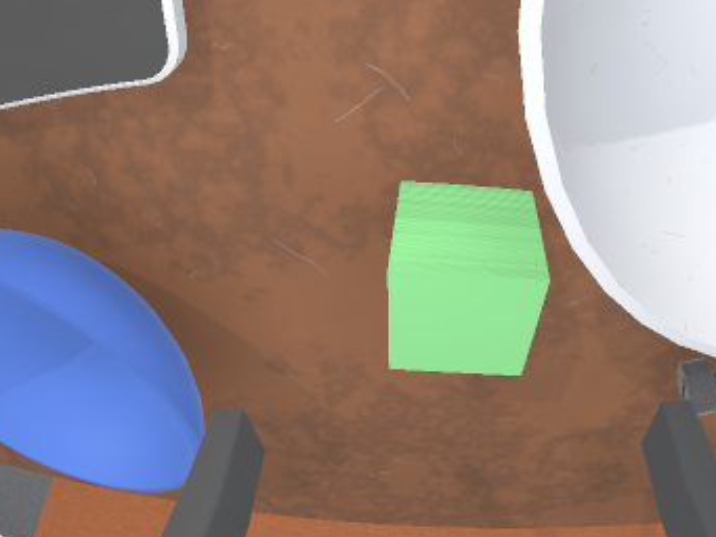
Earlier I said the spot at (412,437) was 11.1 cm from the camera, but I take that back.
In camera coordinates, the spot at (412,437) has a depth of 23.6 cm.
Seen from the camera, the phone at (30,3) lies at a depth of 10.7 cm.
